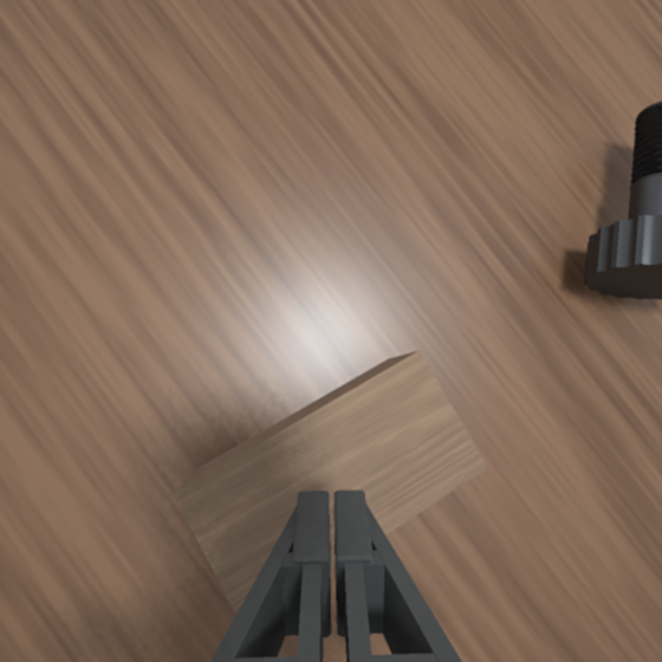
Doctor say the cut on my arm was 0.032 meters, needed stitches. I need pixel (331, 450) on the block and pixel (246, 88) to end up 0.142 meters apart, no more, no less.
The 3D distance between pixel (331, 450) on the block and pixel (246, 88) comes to 0.164 meters.
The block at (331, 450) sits 0.132 meters from the camera.
